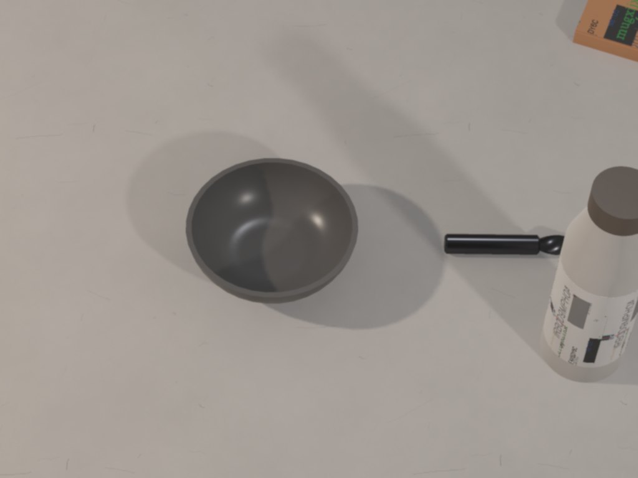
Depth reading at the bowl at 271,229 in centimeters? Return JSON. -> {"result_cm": 87.8}
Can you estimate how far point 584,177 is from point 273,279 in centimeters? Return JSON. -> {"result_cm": 18.6}
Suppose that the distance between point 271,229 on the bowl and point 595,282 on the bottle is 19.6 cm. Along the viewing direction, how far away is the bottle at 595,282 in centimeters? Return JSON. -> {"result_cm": 76.1}
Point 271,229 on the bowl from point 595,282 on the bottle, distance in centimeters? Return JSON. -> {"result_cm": 19.6}
